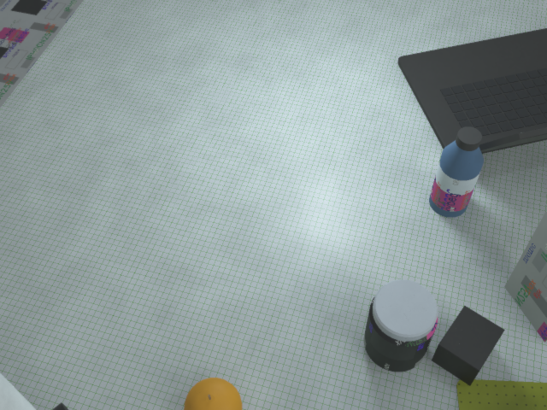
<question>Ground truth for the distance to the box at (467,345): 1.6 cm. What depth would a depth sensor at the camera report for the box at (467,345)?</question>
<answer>That 1.6 cm doesn't fit this picture. I'd estimate 73 cm.</answer>
